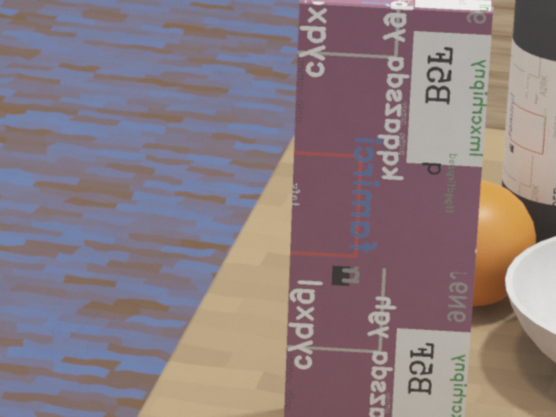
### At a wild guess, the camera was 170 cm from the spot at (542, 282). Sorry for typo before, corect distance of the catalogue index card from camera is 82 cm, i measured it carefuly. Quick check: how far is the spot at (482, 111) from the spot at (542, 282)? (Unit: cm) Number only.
23

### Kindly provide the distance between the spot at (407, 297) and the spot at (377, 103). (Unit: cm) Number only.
8.7

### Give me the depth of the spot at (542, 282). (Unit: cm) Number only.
131.7

